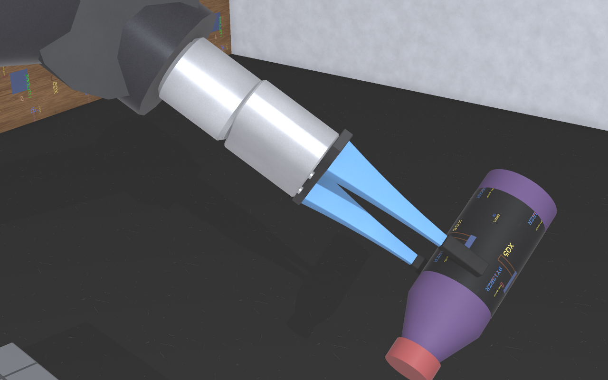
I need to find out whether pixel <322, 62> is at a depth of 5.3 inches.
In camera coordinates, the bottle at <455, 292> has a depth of 22.3 inches.
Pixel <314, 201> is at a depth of 24.3 inches.
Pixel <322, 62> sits 156.6 inches from the camera.
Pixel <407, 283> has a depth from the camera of 93.6 inches.
